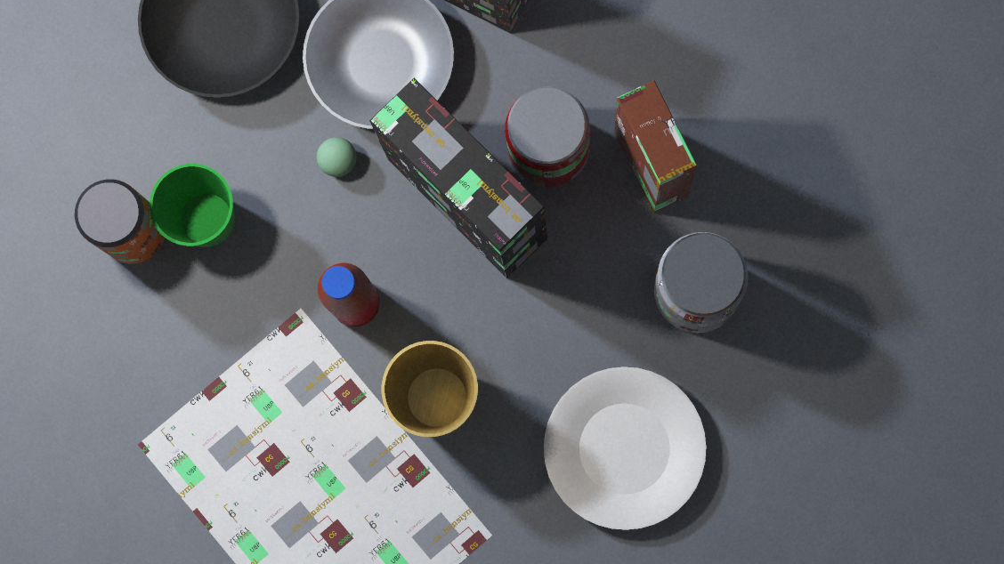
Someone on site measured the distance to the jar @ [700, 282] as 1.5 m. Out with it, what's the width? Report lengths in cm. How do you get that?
Distance from the camera ~ 150.0 cm (your figure)
Endpoints: (659, 262), (739, 302)
Size in the image = sqrt((739 - 659)**2 + (302 - 262)**2) = 89 px
Focal length ~ 2200 px
Actual size = distance from the camera * size in the image / focal length = 150.0 * 89 / 2200 = 6.1 cm
